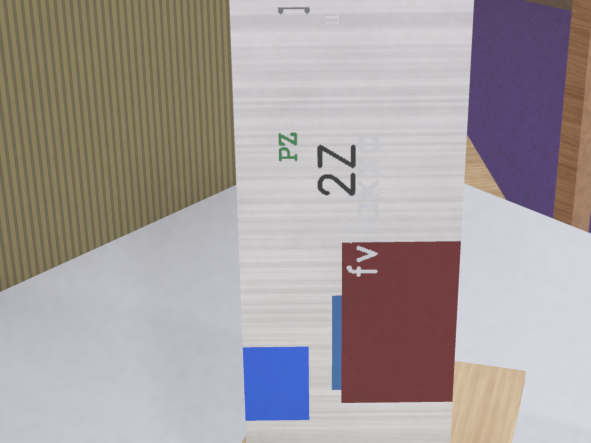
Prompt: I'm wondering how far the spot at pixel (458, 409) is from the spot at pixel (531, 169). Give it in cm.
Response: roughly 305 centimeters

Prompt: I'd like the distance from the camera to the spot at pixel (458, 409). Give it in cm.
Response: roughly 56 centimeters

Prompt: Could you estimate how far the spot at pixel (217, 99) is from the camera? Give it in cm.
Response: roughly 135 centimeters

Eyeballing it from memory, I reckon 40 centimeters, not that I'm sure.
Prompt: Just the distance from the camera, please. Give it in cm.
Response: roughly 135 centimeters

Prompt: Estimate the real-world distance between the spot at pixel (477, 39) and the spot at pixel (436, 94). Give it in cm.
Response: roughly 404 centimeters

